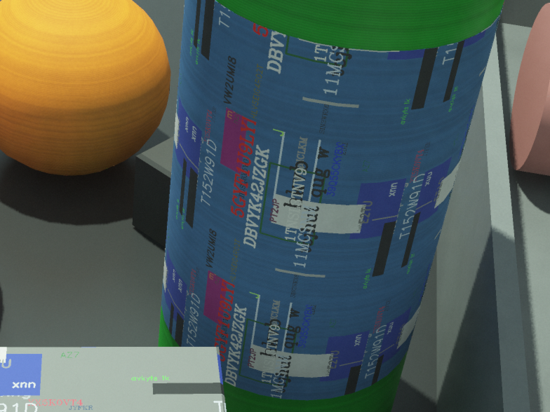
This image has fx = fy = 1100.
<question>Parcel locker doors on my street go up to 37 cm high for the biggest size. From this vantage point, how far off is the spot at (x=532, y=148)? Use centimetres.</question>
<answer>43.4</answer>
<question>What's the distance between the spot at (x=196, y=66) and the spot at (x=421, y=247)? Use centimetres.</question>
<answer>7.6</answer>
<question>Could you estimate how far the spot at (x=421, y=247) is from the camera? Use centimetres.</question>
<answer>28.4</answer>
